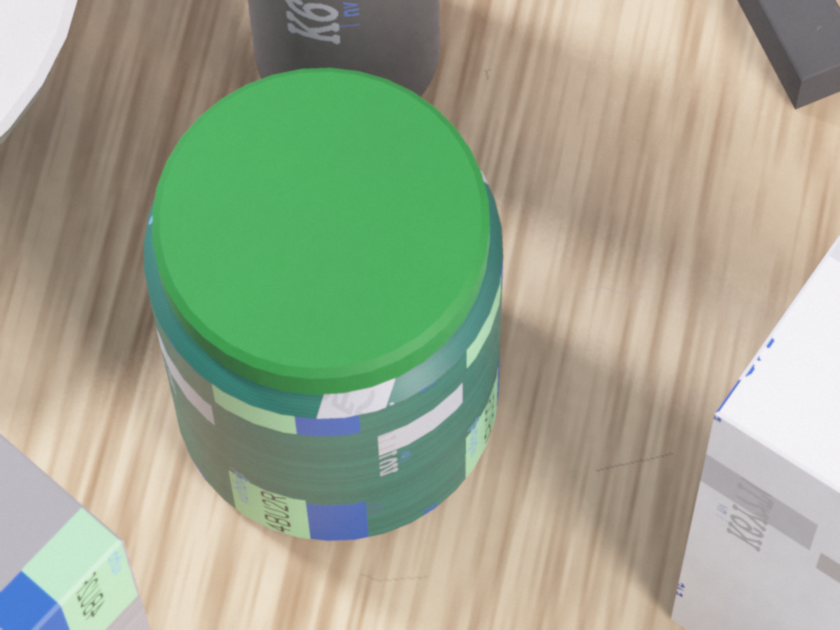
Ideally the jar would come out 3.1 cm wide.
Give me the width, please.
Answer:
about 8.6 cm
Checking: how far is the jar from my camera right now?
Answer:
about 79.7 cm
